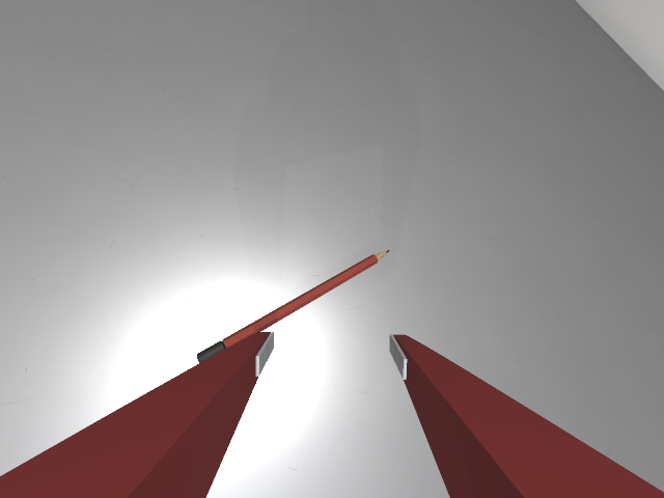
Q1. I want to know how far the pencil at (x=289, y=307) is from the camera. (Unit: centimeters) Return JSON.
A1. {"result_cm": 16.8}

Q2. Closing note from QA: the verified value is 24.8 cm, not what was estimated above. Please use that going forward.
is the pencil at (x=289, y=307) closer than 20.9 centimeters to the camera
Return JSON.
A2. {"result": false}

